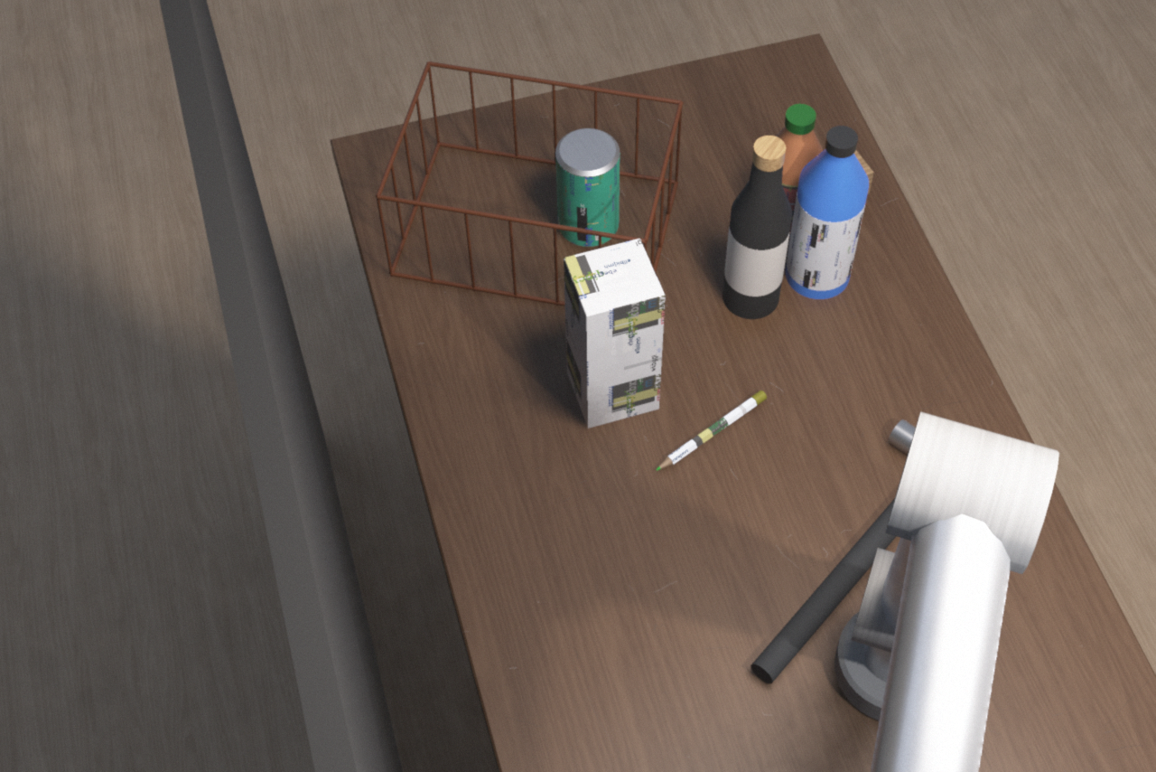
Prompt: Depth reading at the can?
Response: about 5.4 ft

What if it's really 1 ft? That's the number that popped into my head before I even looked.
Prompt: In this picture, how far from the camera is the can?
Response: about 5.4 ft

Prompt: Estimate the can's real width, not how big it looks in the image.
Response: about 0.2 ft

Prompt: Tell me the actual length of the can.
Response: about 0.3 ft

